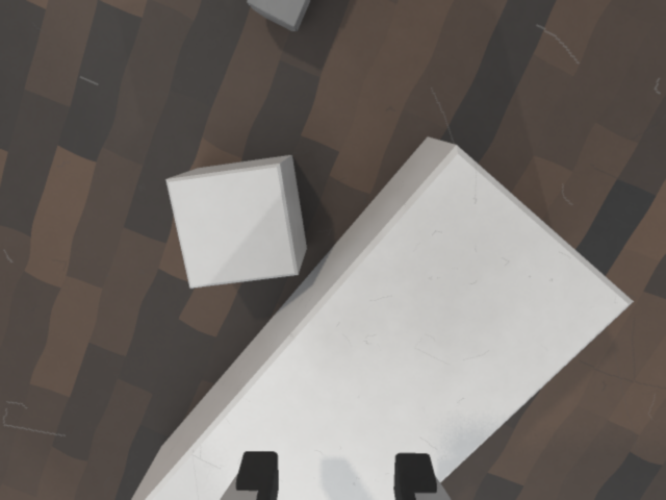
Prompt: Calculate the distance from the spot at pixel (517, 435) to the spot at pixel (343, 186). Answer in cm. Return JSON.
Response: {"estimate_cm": 11.5}

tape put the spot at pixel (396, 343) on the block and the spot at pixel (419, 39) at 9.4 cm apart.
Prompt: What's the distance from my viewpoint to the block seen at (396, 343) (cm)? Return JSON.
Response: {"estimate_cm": 13.2}

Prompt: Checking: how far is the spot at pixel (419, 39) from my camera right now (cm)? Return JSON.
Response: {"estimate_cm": 15.8}

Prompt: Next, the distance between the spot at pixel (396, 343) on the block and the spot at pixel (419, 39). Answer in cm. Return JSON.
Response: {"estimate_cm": 9.4}

